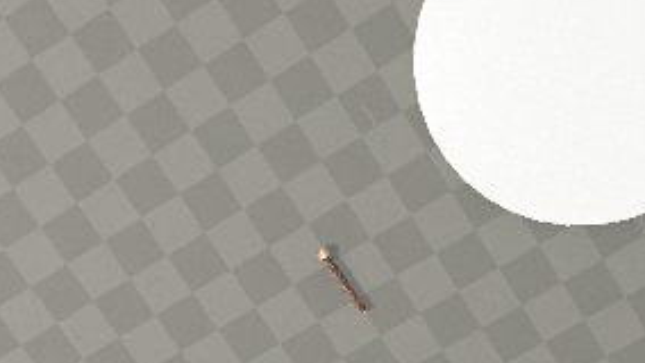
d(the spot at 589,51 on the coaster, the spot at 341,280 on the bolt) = 10.5 cm.
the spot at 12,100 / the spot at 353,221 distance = 11.5 cm.
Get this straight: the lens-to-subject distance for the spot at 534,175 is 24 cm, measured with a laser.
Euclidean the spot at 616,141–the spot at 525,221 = 3.8 cm.
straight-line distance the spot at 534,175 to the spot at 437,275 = 4.5 cm.
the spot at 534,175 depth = 24 cm.
